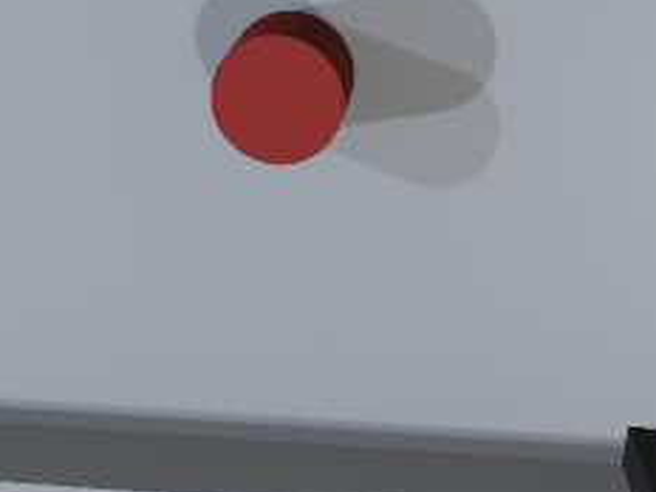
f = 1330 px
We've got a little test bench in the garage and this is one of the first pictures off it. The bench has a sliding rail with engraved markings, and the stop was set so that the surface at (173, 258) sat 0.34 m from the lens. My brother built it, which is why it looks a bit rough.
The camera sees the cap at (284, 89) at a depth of 0.294 m.
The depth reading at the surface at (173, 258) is 0.34 m.
